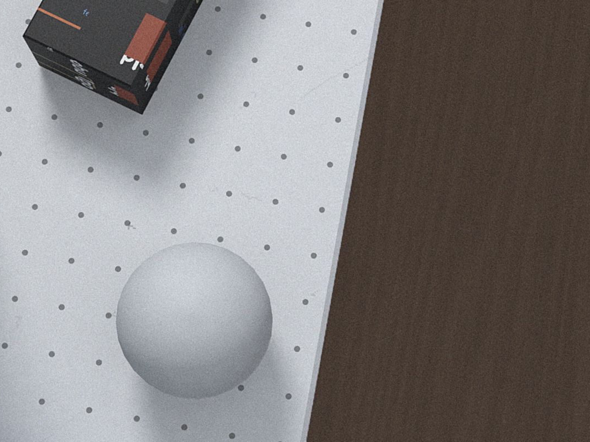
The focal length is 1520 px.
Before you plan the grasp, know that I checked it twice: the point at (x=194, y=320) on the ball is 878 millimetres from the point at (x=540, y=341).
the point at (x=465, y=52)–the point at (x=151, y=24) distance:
884 millimetres
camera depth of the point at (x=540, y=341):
1307 millimetres
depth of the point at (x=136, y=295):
475 millimetres
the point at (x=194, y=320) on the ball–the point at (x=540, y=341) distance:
878 millimetres
